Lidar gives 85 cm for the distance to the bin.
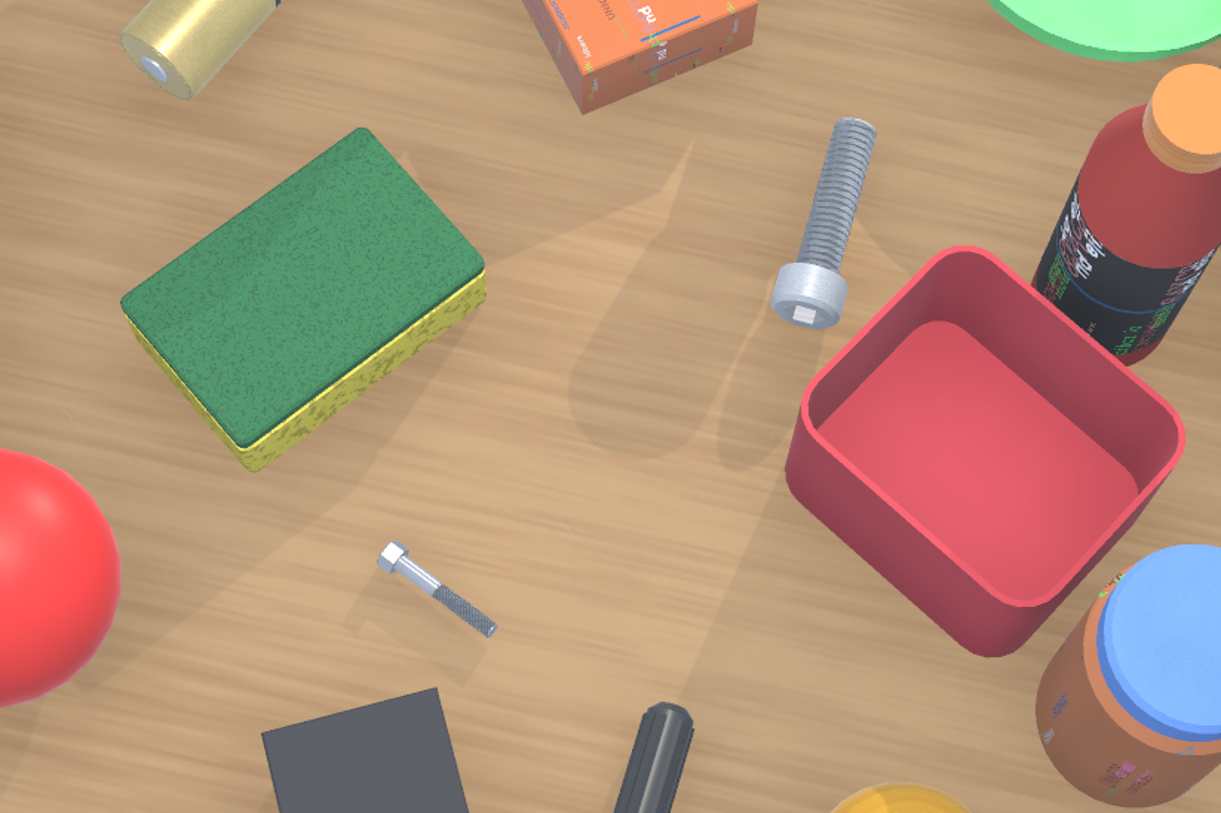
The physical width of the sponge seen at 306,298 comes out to 7.3 cm.
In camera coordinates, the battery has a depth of 85.2 cm.
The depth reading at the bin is 85 cm.
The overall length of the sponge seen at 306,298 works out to 10.7 cm.
